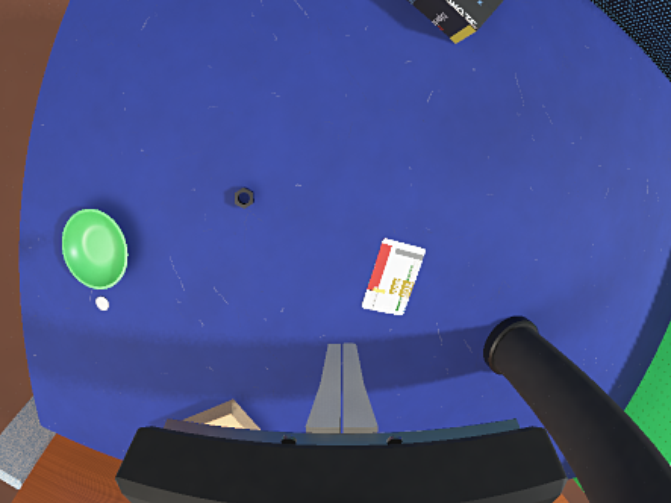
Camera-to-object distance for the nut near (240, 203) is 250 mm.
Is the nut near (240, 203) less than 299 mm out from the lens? yes
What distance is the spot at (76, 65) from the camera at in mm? around 205 mm
